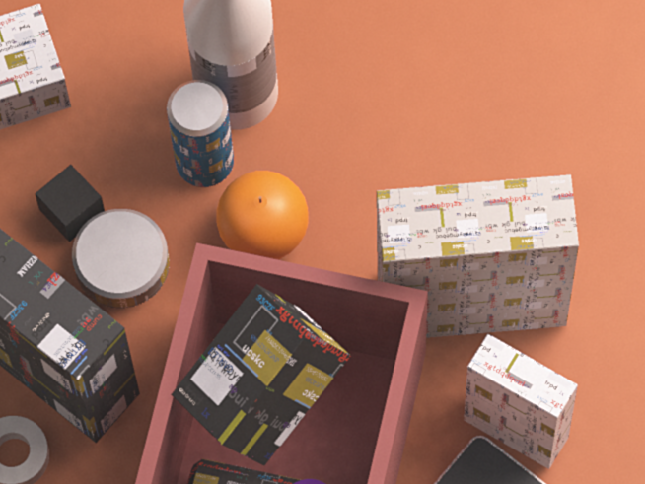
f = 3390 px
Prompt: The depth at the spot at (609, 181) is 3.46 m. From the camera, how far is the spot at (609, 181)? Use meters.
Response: 3.46

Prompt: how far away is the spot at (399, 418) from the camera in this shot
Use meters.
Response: 3.2

